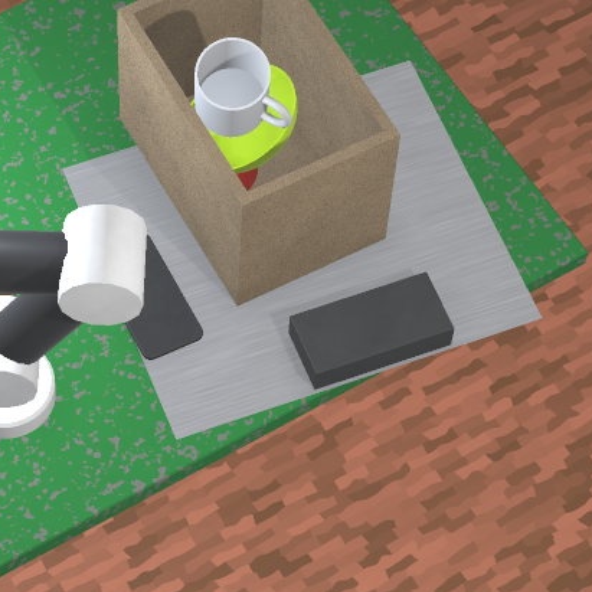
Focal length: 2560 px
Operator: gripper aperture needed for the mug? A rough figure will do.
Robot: 0.1m
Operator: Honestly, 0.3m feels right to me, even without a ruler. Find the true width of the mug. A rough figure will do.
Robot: 0.1m
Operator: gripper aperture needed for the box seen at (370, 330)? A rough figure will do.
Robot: 0.1m
